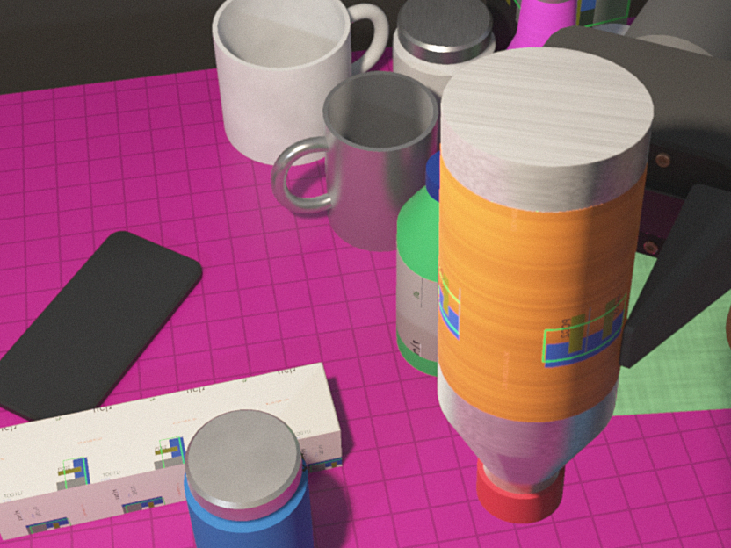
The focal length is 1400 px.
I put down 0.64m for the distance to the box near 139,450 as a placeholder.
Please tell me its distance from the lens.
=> Roughly 0.763m.
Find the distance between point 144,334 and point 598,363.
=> Close to 0.482m.
